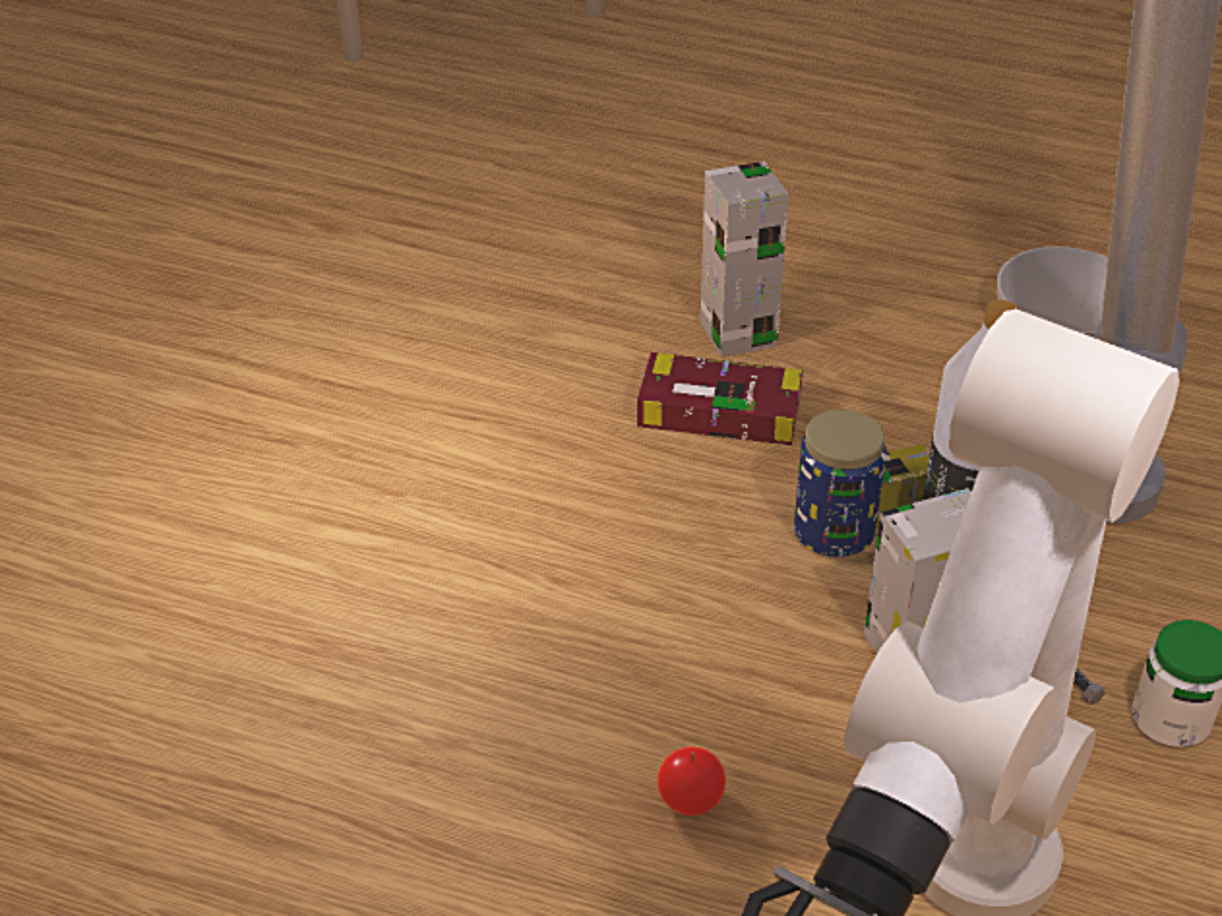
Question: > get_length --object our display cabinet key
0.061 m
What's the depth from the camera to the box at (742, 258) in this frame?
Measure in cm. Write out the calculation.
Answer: Physical span ≈ 21.9 cm
Opposite edges: (740, 354), (747, 166)
Apparent span = √((747 − 740)² + (354 − 166)²) = 188 px
Focal length ≈ 1670 px
Depth = focal length × physical span ÷ apparent span = 1670 × 21.9 ÷ 188 = 194.5 cm
